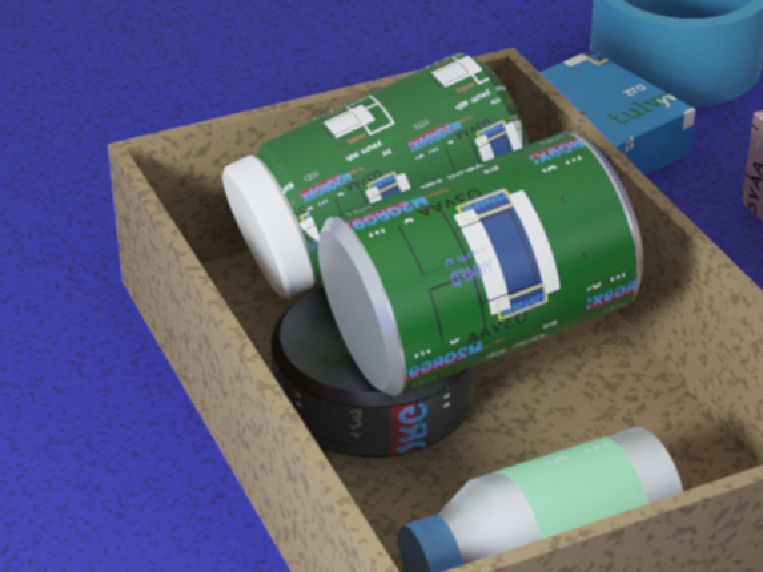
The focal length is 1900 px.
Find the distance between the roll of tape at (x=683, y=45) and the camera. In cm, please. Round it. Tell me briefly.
Its depth is about 97 cm.
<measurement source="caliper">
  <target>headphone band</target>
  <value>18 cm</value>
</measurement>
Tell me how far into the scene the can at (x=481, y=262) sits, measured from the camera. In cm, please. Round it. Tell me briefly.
The can at (x=481, y=262) sits about 71 cm away.
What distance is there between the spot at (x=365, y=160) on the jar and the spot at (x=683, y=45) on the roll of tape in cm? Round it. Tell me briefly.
Somewhere around 25 cm.
